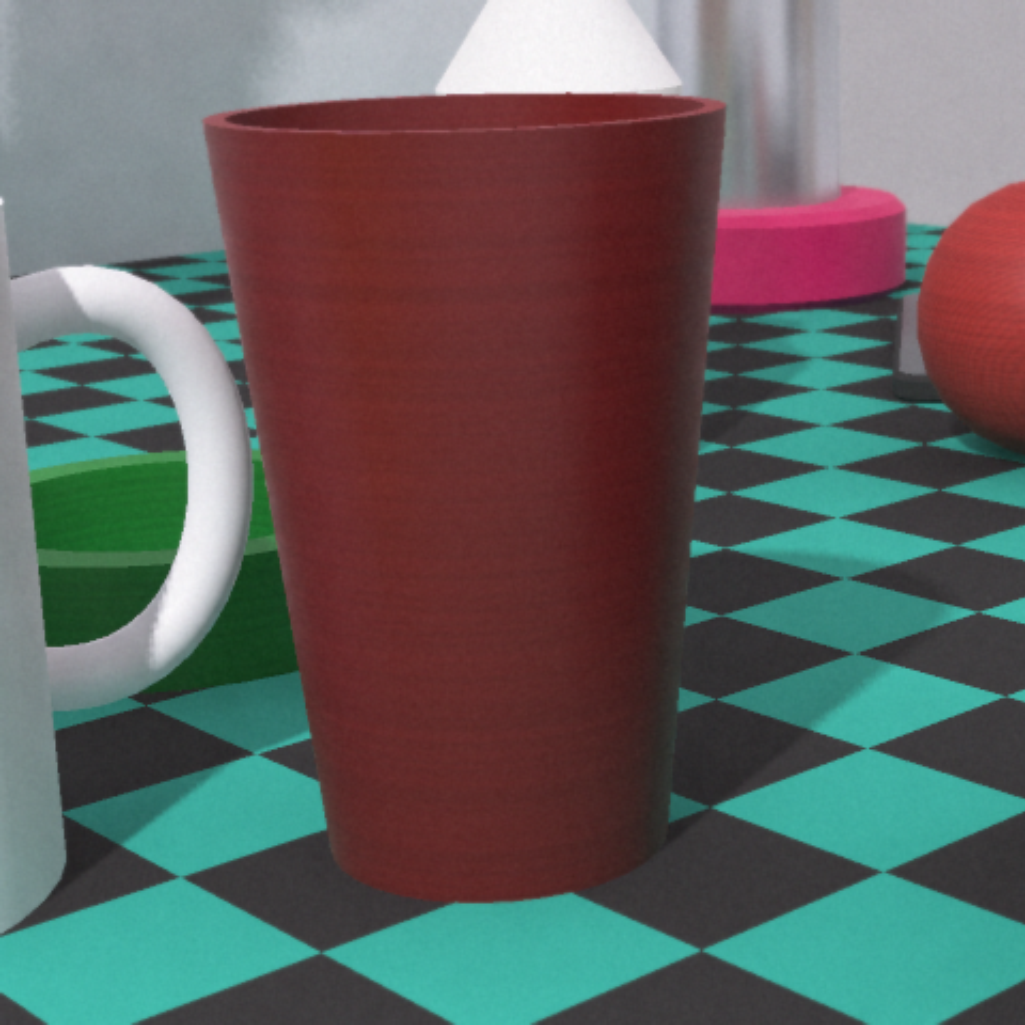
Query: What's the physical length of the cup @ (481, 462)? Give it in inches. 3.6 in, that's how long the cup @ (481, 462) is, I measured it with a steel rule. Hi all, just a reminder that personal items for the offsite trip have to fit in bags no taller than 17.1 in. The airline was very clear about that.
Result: 3.6 in
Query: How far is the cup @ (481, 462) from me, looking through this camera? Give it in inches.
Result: about 8.6 in
